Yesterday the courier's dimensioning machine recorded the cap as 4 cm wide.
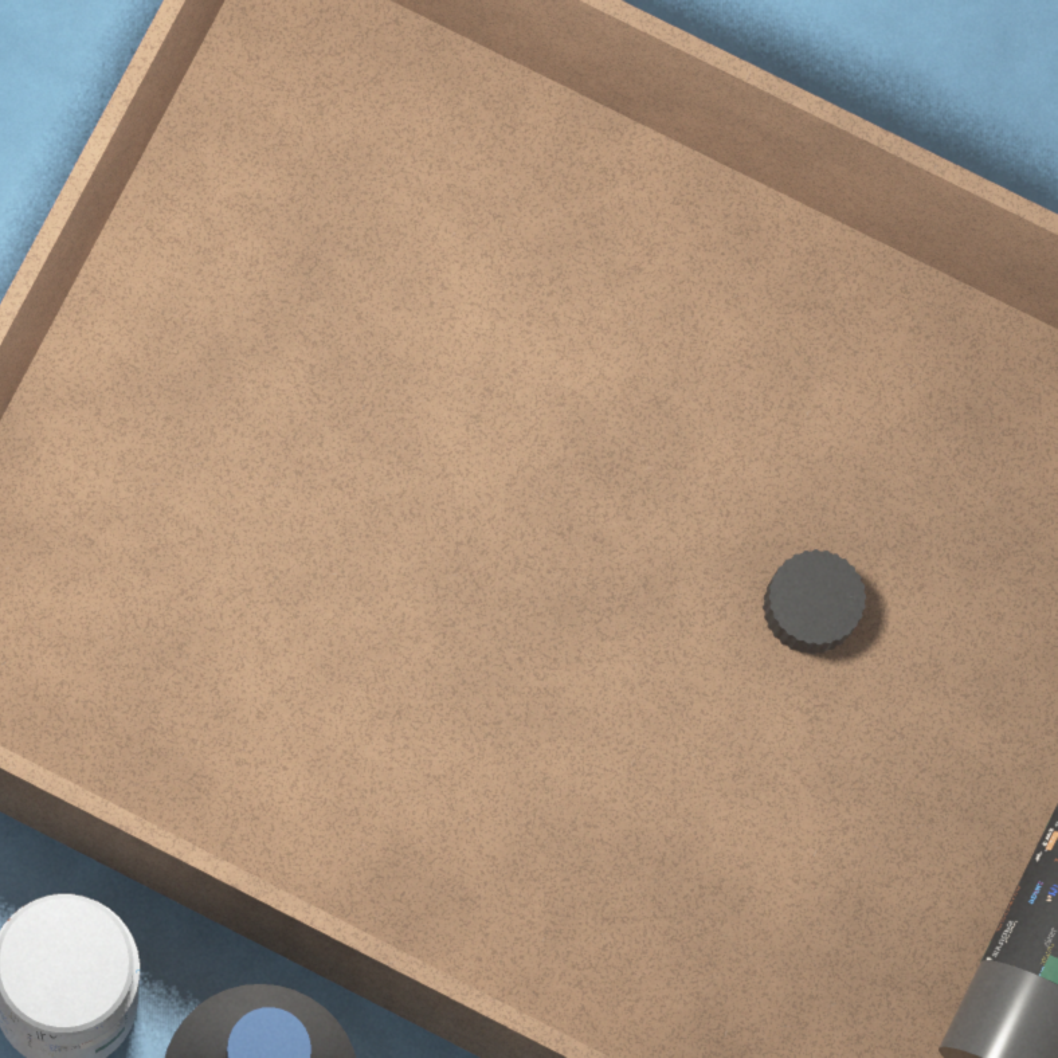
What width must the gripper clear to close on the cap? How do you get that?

Physical span = 4.0 cm (from the question)
Answer: 4.0 cm
